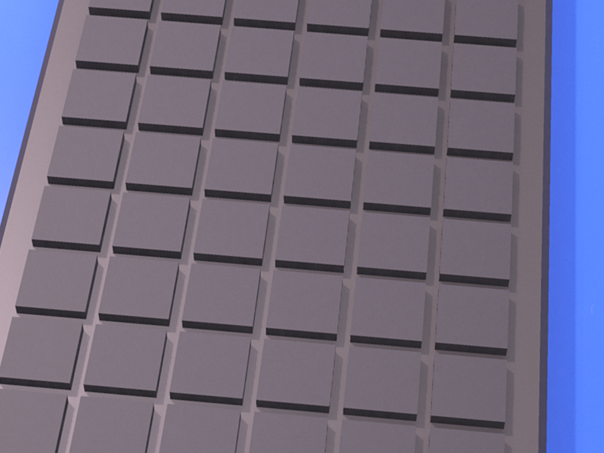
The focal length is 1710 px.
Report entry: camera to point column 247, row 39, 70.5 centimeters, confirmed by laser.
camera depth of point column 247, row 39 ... 70.5 centimeters.
